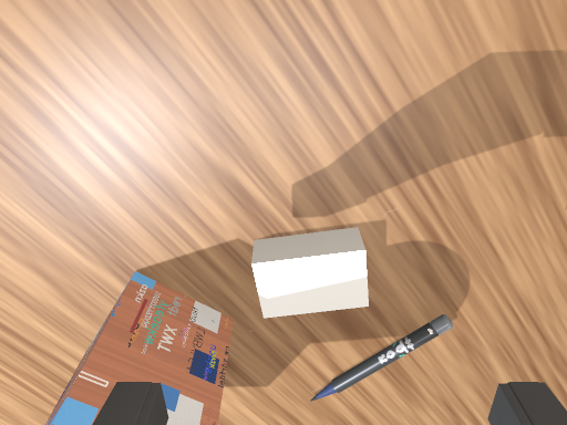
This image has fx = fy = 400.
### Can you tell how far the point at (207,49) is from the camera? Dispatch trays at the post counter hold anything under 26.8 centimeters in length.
14.3 centimeters

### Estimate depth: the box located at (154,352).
16 centimeters

